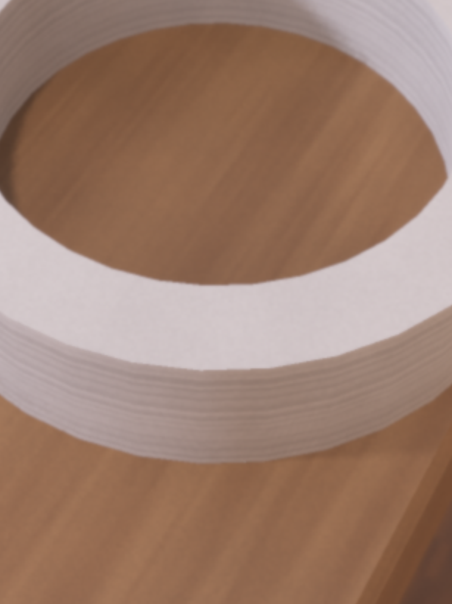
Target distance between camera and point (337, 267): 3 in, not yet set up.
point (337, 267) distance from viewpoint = 8 in
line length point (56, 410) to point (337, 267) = 2 in
